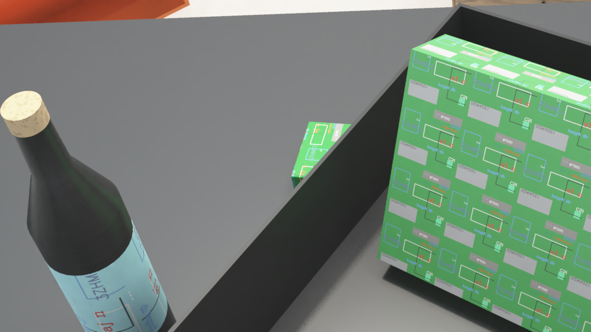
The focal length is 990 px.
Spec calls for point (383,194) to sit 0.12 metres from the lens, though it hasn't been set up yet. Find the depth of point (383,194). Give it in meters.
0.982 m
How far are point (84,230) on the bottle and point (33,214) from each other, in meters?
0.042 m
